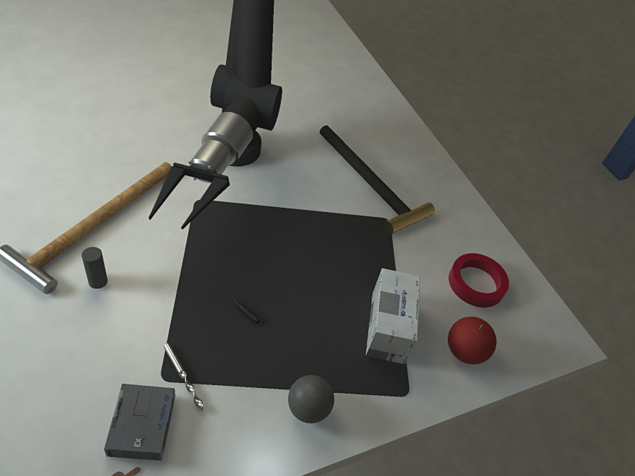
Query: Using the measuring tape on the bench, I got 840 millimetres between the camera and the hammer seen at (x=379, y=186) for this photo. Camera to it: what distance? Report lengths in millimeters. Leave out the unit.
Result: 840
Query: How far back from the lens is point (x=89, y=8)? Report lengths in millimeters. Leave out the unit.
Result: 1066
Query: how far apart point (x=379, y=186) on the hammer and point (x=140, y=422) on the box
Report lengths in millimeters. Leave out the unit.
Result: 459
